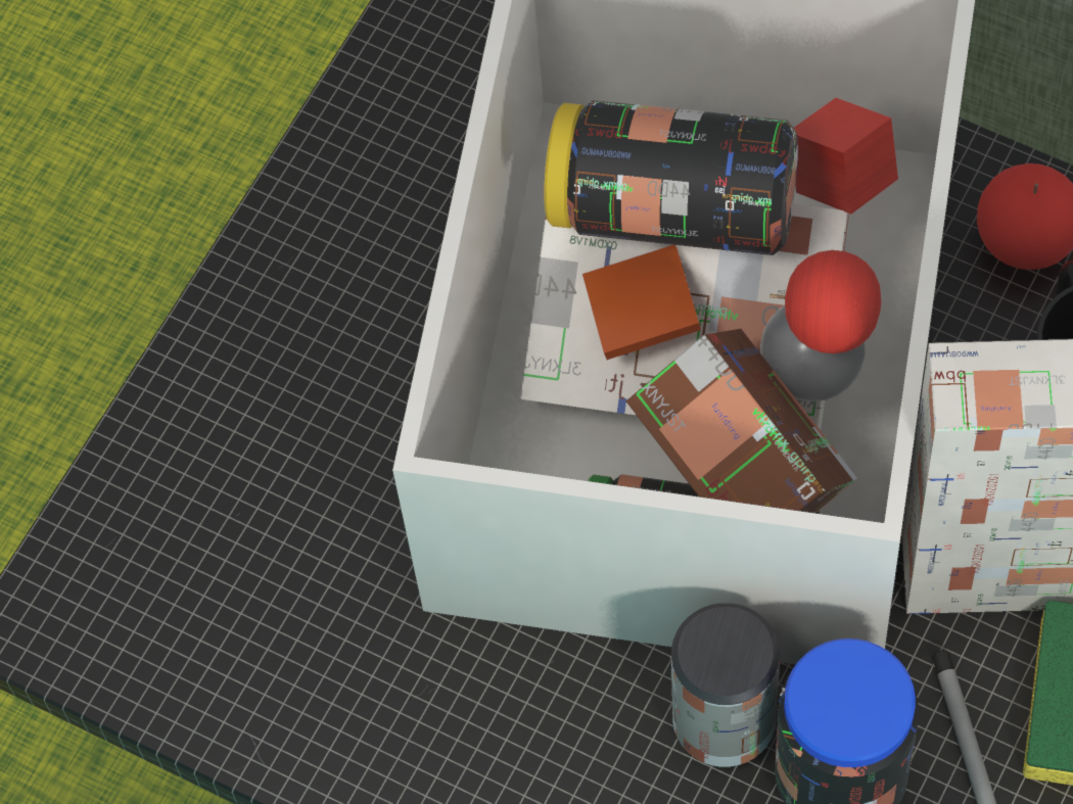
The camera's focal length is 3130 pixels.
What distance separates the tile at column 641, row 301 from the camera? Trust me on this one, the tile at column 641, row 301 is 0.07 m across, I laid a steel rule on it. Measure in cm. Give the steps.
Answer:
Actual size = 7.0 cm, as given
Edges: (594, 316), (687, 287)
Size in the image = sqrt((687 - 594)^2 + (316 - 287)^2) = 97 px
Depth = focal length * actual size / size in the image = 3130 * 7.0 / 97 = 225.9 cm
